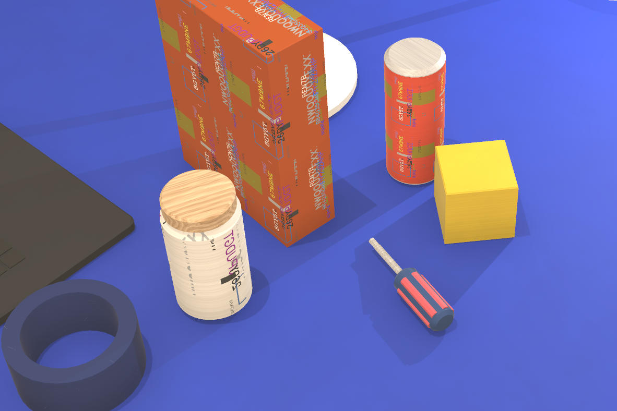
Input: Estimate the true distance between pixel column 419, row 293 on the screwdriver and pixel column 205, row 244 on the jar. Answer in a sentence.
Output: Taking depth into account, pixel column 419, row 293 on the screwdriver and pixel column 205, row 244 on the jar are 18 cm apart.
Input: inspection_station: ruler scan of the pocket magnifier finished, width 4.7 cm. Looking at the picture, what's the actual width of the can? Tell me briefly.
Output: For the can, the width is 5.1 cm.
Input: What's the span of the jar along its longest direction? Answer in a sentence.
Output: The span of the jar along its longest direction is 12.7 cm.
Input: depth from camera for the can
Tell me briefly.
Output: The depth at the can is 104.6 cm.
